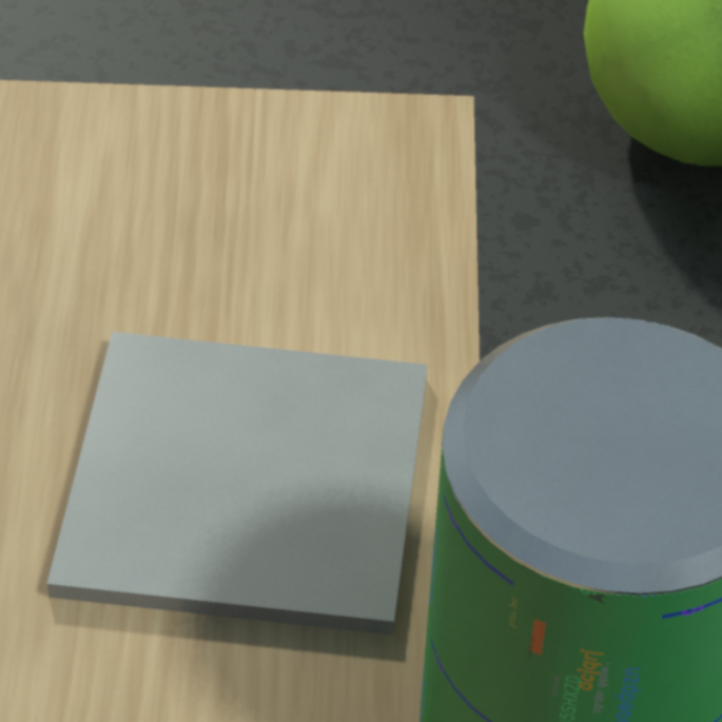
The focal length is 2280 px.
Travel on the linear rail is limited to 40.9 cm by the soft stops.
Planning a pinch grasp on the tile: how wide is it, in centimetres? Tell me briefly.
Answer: That'd be about 8.7 cm.
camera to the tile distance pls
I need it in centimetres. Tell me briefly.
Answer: Somewhere near 58.7 cm.
